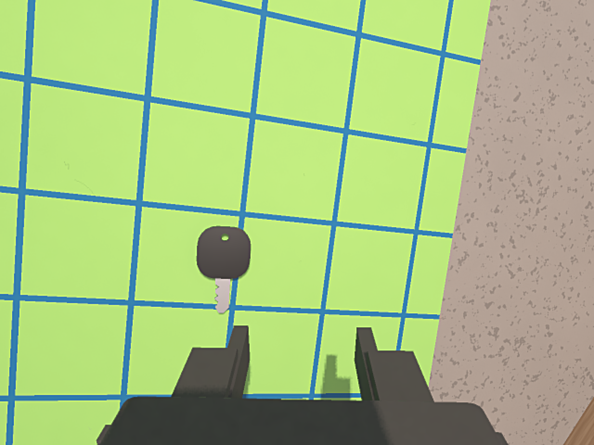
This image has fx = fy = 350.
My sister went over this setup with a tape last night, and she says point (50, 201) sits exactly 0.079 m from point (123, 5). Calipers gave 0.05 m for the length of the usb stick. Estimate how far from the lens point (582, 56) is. The depth is 0.173 m.
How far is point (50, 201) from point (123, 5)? Straight line: 0.079 m.
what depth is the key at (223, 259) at The camera is 0.146 m from the key at (223, 259).
